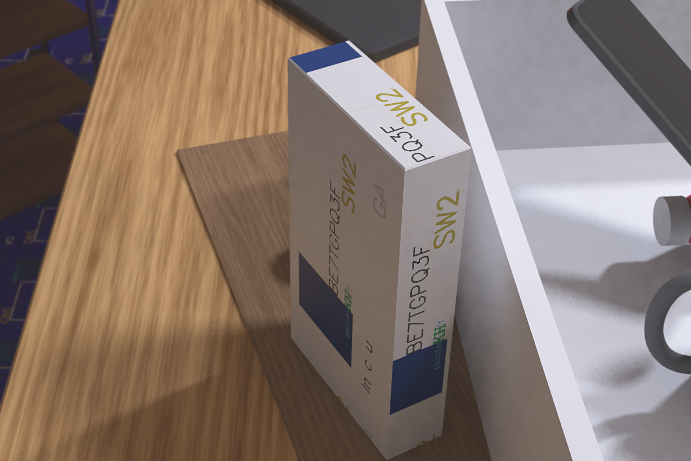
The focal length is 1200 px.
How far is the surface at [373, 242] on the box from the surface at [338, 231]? 36 millimetres
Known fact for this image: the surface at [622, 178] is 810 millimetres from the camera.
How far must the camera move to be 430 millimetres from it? 380 millimetres
